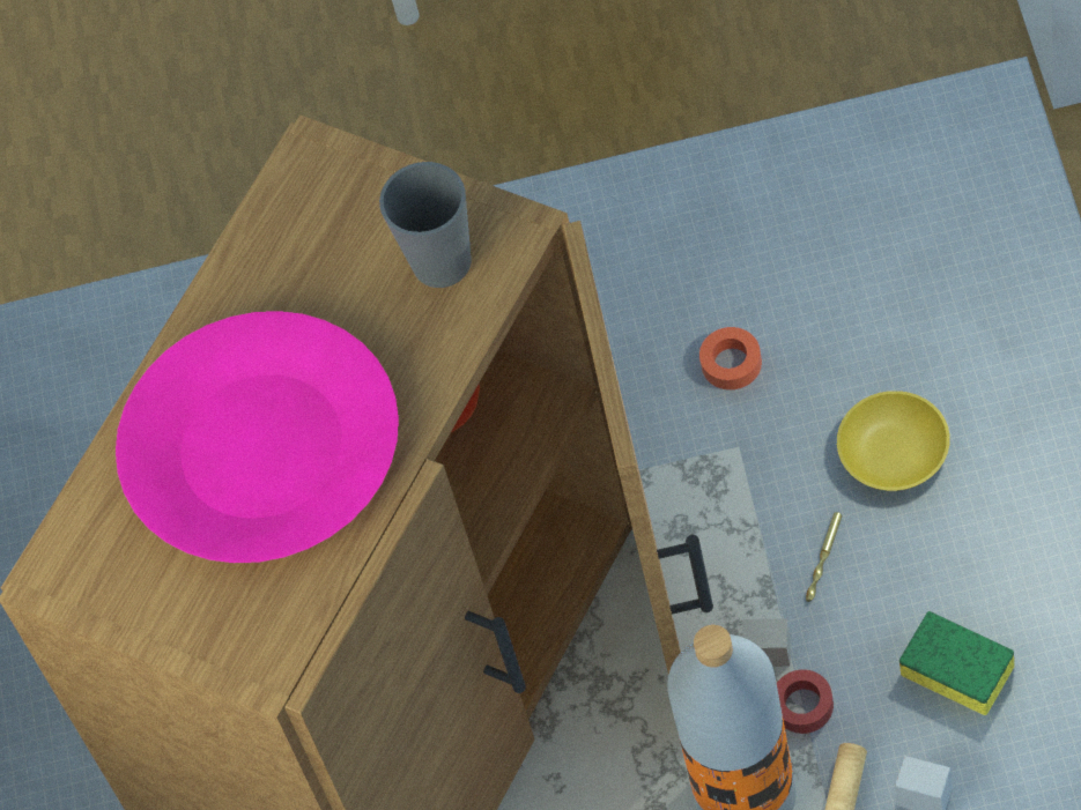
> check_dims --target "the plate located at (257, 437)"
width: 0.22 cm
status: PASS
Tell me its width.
That 0.22 cm doesn't fit this picture. I'd estimate 0.22 m.

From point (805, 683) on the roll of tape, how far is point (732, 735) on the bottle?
0.26 m

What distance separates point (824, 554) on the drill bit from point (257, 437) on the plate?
0.67 m

